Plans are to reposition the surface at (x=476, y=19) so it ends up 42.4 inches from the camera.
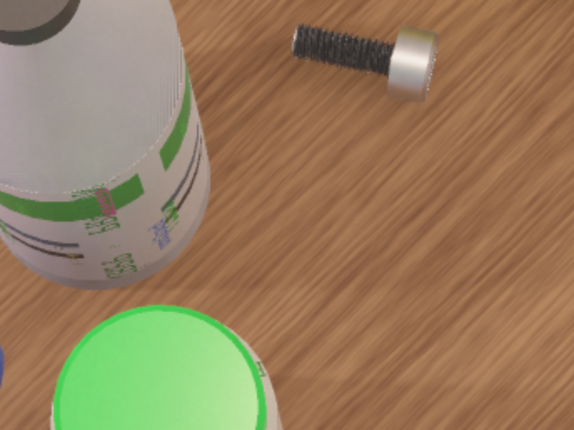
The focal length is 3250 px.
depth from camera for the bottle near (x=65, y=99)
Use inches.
Around 32.6 inches.
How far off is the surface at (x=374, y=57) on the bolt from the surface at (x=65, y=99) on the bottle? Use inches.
Around 7.3 inches.
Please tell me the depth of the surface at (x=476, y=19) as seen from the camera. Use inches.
Around 39.8 inches.
